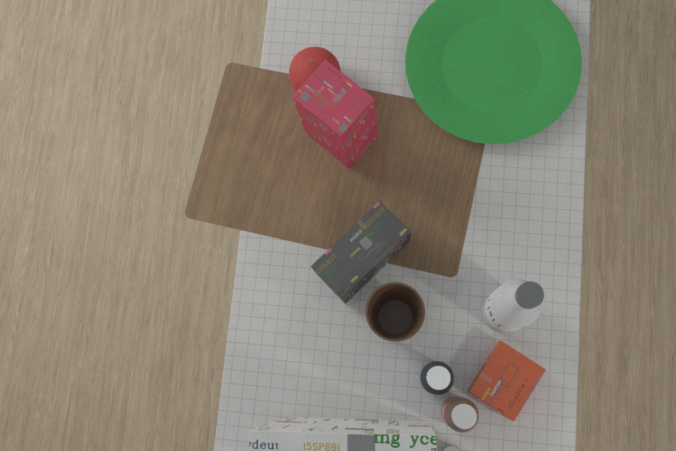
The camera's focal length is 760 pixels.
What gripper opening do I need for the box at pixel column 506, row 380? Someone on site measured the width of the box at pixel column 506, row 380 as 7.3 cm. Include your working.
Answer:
Physical size ~ 7.3 cm (from the question)
There's nothing to calculate: the width is 7.3 cm.
